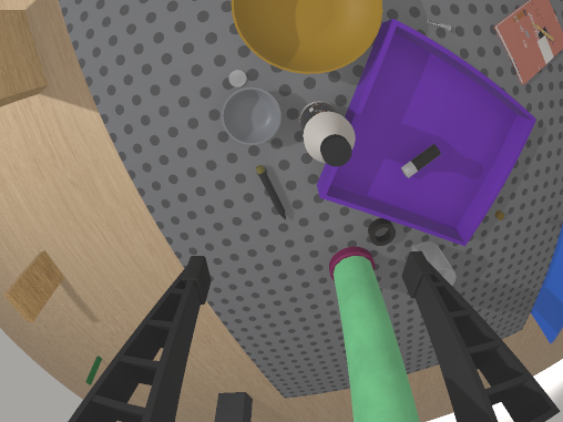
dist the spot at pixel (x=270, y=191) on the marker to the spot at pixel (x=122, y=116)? roughly 279mm
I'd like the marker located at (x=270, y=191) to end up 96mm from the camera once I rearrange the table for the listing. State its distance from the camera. 451mm from the camera.
